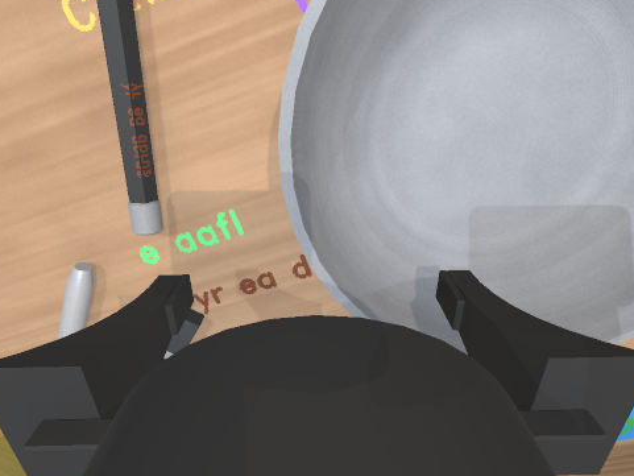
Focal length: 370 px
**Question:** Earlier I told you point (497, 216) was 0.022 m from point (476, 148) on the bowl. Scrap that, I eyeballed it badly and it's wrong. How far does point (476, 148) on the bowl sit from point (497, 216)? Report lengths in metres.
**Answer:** 0.027 m

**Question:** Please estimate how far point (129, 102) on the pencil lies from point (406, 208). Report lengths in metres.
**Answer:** 0.096 m

